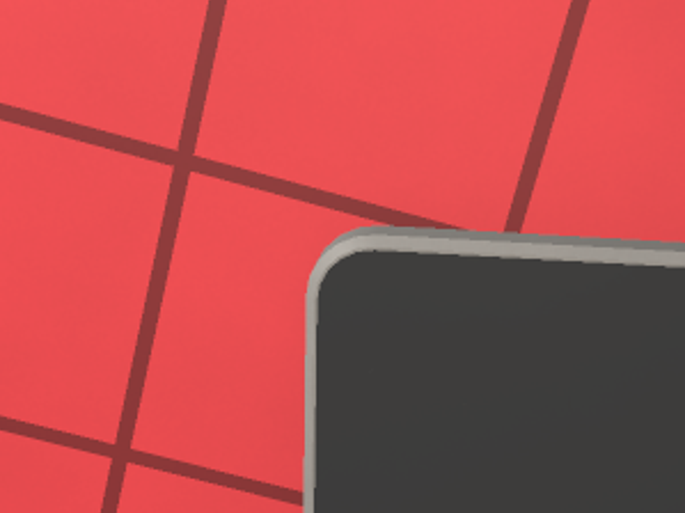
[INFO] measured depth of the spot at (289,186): 19 cm
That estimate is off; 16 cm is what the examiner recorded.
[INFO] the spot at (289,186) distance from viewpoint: 16 cm
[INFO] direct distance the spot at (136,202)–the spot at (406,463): 5 cm
